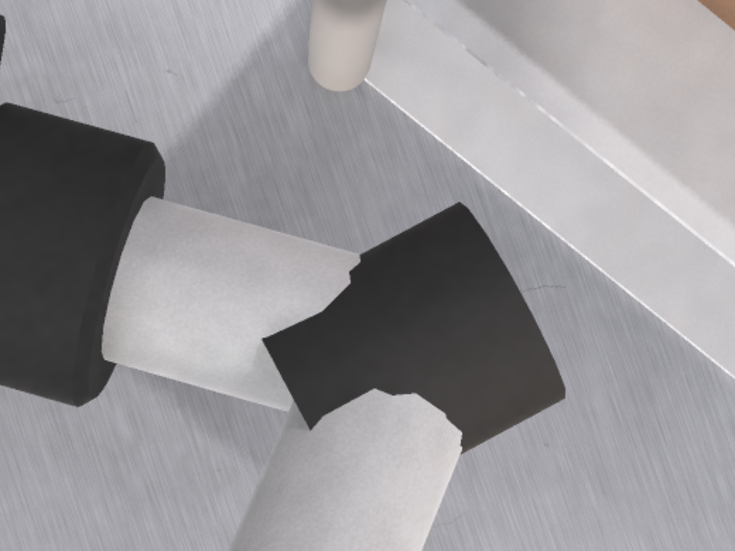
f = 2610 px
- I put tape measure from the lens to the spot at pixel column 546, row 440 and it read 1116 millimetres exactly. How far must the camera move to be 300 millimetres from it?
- That would be 816 millimetres.
